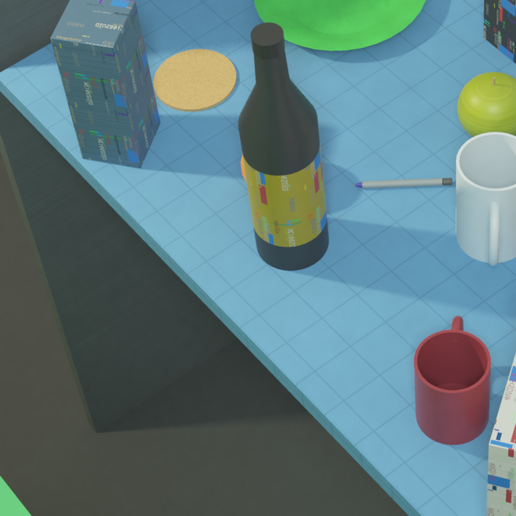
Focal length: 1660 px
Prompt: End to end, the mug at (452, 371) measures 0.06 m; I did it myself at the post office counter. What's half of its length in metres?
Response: 0.03 m

